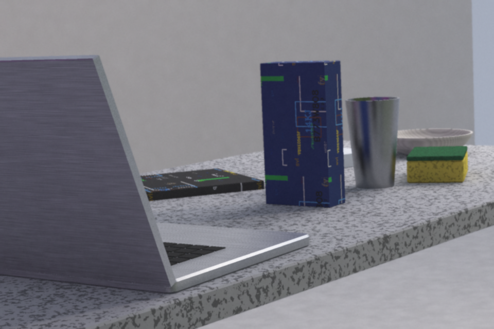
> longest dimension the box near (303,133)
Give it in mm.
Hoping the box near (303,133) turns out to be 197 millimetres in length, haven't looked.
Around 172 millimetres, longest side.
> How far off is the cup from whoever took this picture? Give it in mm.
The depth is 1550 millimetres.
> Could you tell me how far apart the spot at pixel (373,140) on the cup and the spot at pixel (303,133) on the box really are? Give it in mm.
roughly 149 millimetres
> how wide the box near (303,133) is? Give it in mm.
It's about 97 millimetres across.
